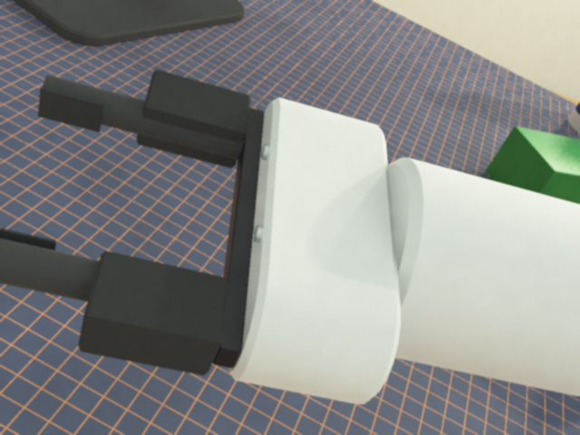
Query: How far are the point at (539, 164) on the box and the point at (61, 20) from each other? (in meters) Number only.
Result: 0.385
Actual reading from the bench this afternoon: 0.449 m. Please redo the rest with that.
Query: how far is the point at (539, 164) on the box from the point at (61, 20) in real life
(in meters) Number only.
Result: 0.449
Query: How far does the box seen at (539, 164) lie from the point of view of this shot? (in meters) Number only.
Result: 0.667
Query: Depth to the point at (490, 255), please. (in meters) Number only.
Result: 0.234
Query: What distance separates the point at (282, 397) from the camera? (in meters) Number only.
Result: 0.402
